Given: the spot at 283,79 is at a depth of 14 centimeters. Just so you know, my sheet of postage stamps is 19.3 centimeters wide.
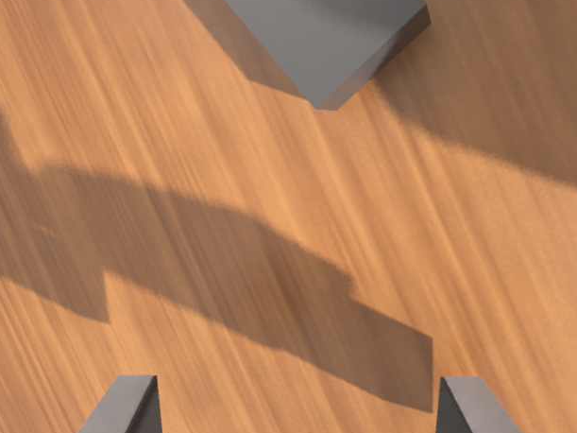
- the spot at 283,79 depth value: 14 centimeters
